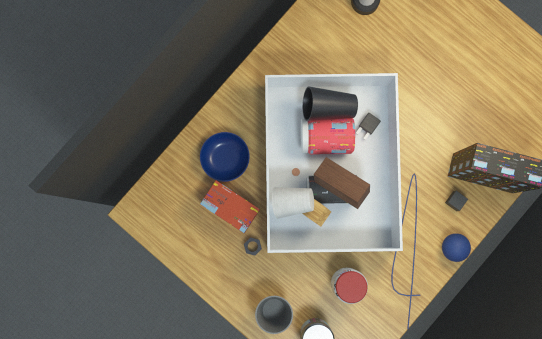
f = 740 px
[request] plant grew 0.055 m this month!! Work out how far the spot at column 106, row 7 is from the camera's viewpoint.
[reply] 2.71 m
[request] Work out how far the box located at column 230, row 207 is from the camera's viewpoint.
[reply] 1.71 m
